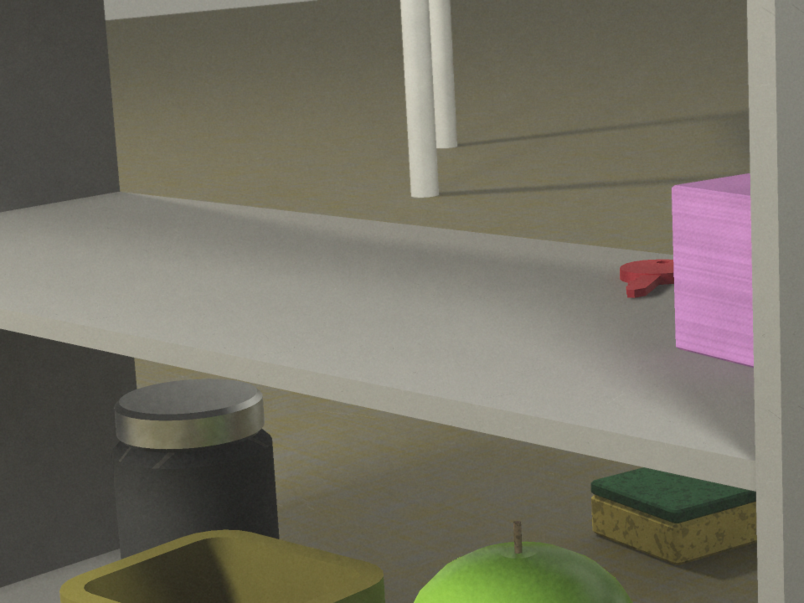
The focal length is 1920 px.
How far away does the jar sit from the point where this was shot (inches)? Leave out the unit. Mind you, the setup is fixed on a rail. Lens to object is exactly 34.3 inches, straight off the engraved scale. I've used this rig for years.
34.3

